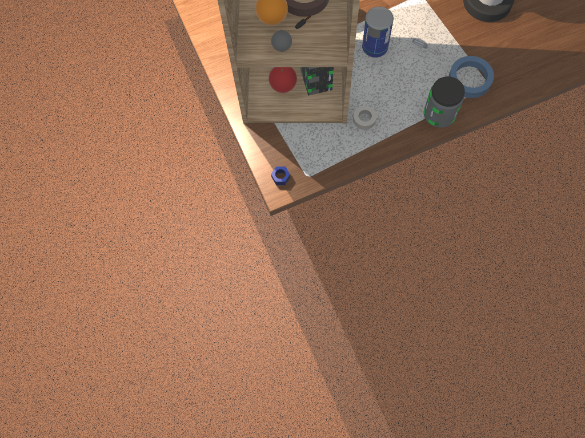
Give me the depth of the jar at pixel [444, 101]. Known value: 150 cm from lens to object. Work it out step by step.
Distance from the camera = 150.0 cm (your figure)
So the depth is 150.0 cm.
